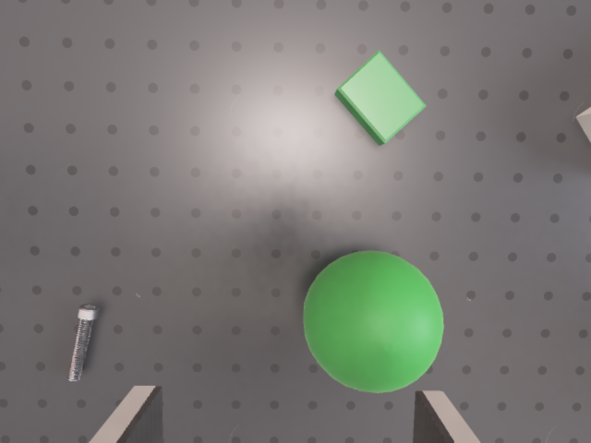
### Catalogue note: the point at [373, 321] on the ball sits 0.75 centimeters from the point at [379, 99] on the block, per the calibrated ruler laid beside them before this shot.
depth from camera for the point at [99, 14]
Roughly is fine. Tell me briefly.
18 centimeters.

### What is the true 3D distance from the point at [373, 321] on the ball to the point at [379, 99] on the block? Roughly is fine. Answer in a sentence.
It looks closer to 10 centimeters, so I'd double-check that 0.75 centimeters.

